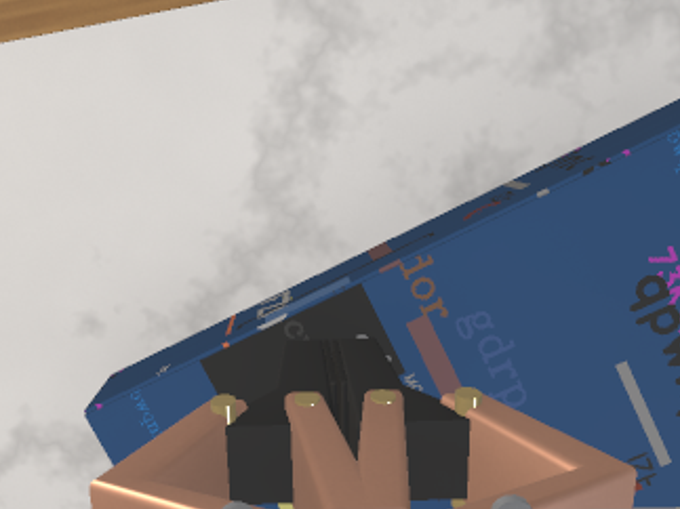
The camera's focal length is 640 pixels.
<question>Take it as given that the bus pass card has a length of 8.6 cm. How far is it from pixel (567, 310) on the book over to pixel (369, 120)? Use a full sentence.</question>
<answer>The vector from pixel (567, 310) on the book to pixel (369, 120) has a length of 7 cm.</answer>
